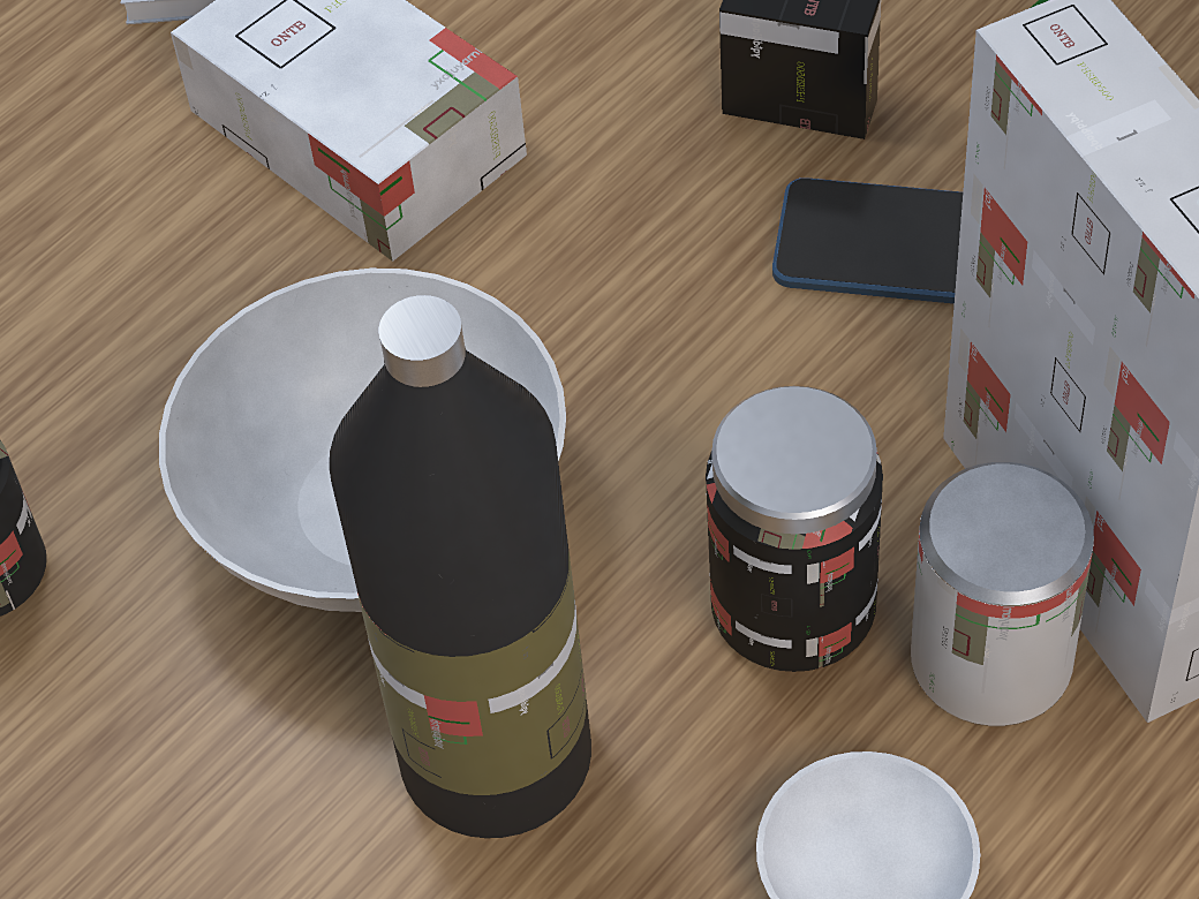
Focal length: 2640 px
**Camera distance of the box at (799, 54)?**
137.8 centimeters

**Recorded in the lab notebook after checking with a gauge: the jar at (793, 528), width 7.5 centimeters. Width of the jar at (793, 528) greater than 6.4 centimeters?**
yes

